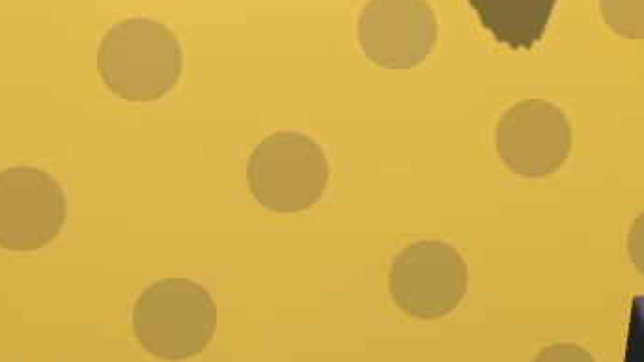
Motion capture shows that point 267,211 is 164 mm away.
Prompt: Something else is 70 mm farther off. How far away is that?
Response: 234 mm

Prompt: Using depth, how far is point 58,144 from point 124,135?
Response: around 11 mm

